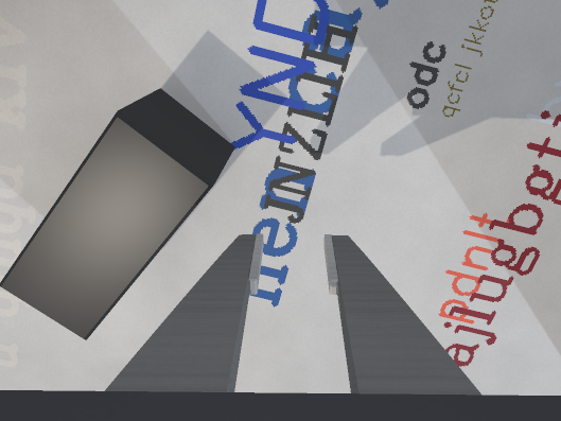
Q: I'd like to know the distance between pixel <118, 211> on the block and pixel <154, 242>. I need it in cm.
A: 1.4 cm
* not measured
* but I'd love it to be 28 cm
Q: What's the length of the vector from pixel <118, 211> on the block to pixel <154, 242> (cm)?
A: 1.4 cm
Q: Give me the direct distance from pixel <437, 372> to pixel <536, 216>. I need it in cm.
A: 11.5 cm
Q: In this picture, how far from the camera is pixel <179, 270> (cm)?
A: 19.3 cm
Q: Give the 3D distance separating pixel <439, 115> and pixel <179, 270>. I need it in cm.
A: 11.6 cm
